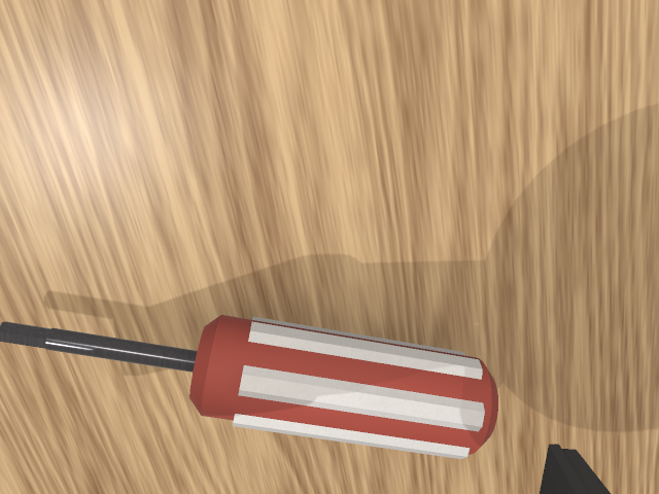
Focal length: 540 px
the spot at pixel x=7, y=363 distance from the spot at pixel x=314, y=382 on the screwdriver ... 0.08 m.
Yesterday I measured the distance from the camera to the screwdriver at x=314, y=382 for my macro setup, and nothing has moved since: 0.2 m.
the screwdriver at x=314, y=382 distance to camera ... 0.2 m.
